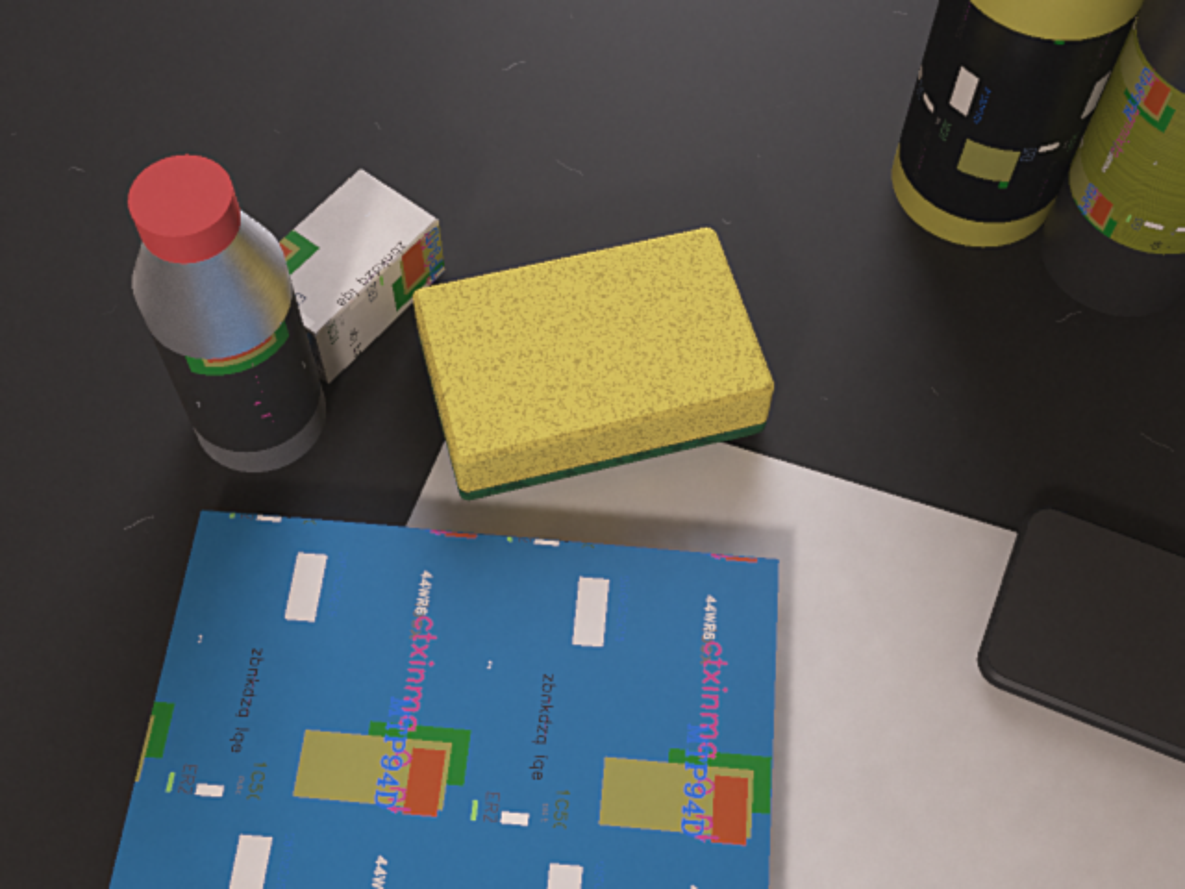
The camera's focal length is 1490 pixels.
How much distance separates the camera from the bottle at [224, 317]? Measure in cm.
45.3
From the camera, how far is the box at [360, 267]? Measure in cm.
53.6
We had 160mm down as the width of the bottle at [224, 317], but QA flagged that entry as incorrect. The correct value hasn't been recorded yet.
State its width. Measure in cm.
4.6
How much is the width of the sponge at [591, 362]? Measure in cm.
7.8
